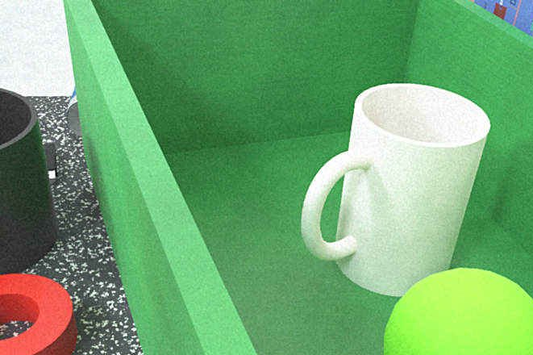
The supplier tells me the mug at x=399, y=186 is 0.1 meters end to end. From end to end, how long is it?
0.1 meters
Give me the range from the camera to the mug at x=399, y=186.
0.27 meters
